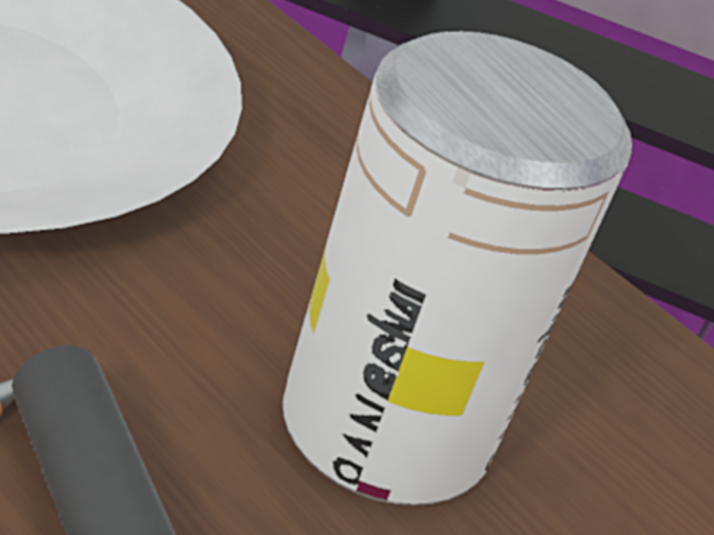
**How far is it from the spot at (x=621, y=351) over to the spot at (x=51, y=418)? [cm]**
21 cm

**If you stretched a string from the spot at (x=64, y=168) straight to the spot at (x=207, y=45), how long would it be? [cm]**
9 cm

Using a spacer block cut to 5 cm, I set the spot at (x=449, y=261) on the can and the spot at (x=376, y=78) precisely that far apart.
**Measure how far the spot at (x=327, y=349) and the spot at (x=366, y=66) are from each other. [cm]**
140 cm

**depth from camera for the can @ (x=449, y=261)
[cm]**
32 cm

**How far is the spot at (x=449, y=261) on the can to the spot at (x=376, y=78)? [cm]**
5 cm

